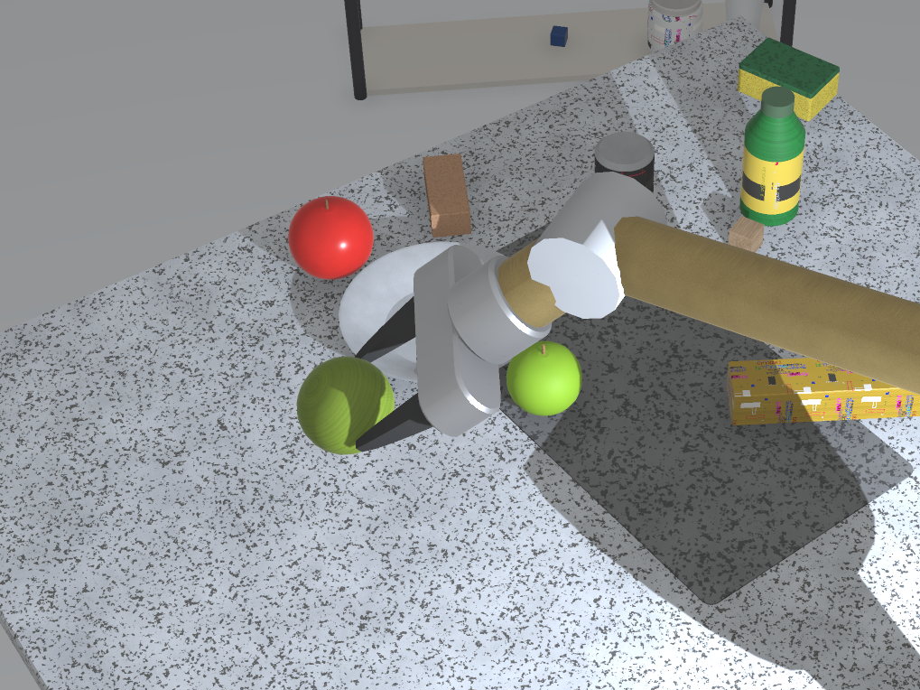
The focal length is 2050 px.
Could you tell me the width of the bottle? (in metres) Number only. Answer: 0.06
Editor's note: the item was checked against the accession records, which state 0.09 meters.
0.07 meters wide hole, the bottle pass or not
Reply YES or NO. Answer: NO
